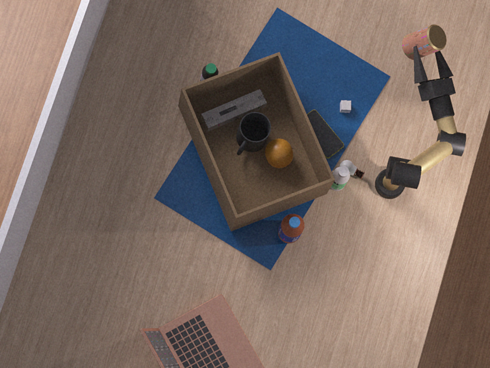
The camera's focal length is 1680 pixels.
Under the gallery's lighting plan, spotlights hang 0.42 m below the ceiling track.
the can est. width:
0.07 m
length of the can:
0.13 m
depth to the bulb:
4.84 m
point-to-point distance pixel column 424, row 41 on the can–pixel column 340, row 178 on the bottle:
0.45 m
